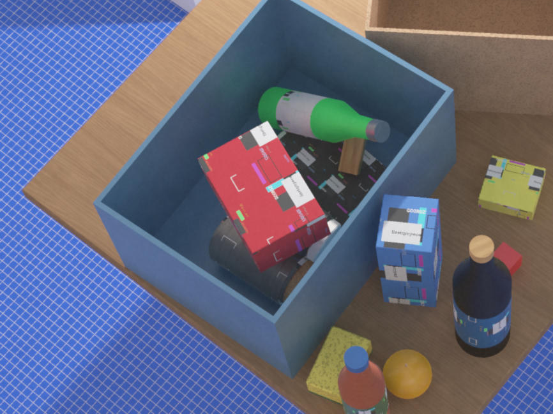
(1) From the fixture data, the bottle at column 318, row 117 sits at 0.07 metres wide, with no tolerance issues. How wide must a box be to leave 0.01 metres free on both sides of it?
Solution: 0.09 metres
